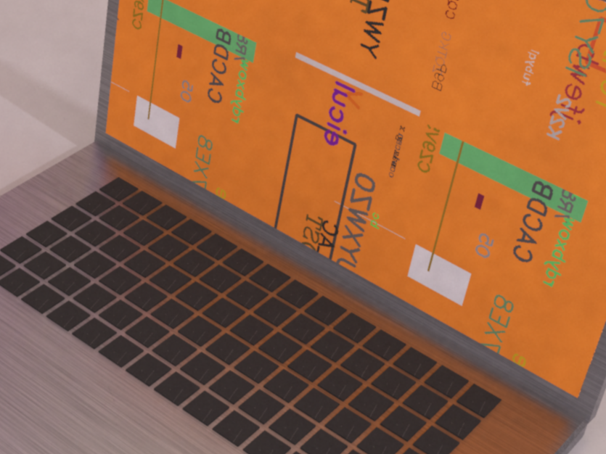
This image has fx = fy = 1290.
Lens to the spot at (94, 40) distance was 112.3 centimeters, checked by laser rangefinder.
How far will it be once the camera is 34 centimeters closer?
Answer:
Going by the figure you gave, it's 78.3 centimeters.
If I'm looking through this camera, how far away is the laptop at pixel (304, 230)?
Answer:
88.3 centimeters from the camera.
